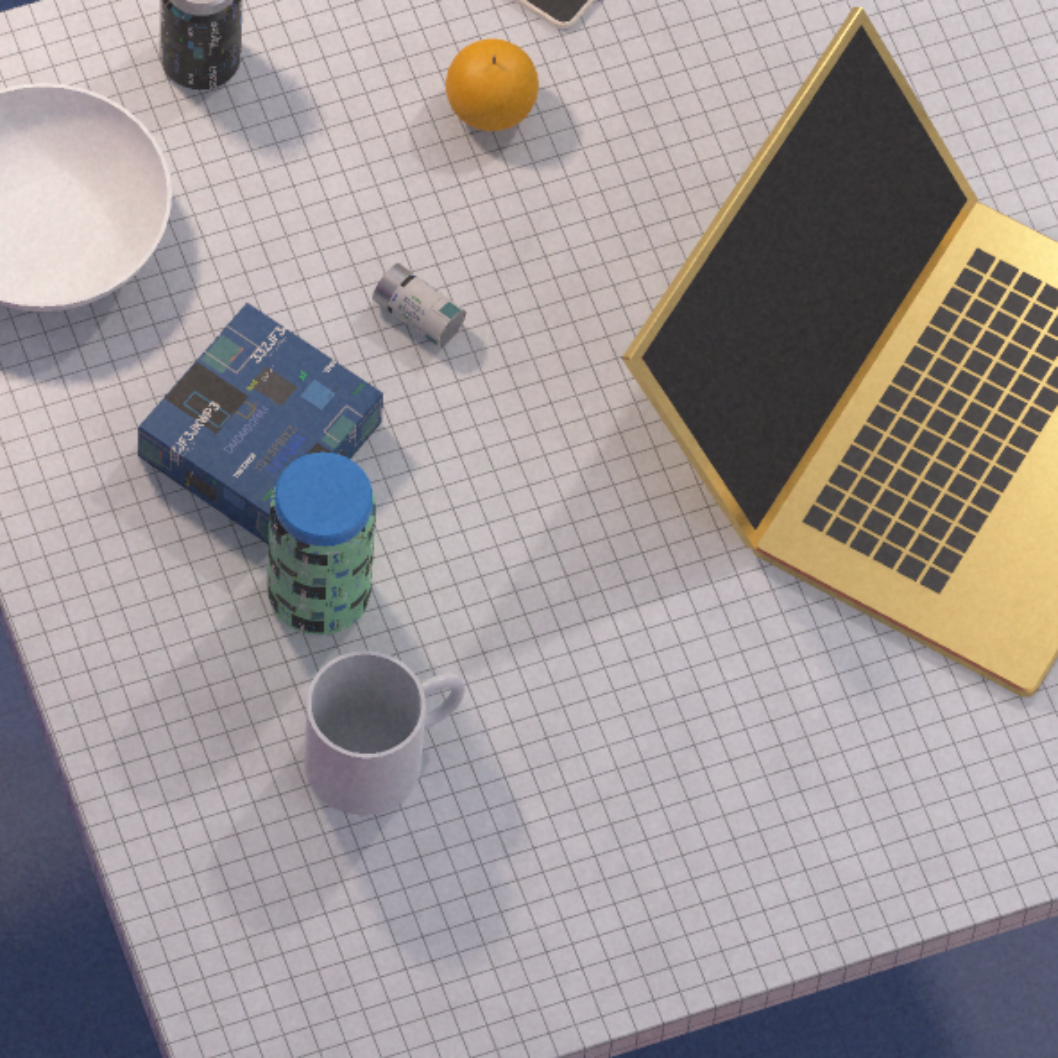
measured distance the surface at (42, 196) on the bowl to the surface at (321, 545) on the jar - 0.43 m
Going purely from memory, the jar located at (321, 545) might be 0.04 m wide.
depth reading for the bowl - 5.22 m
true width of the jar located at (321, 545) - 0.07 m
